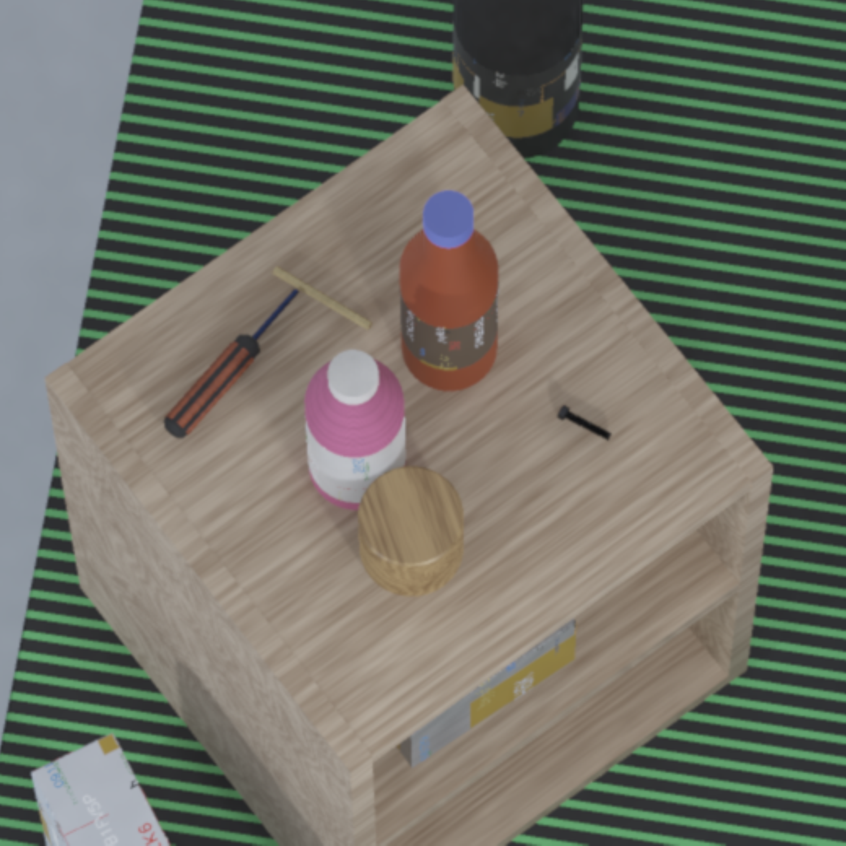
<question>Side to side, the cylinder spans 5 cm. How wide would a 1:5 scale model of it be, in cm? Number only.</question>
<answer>1</answer>
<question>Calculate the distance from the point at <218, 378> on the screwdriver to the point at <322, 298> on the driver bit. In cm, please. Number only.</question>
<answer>7</answer>
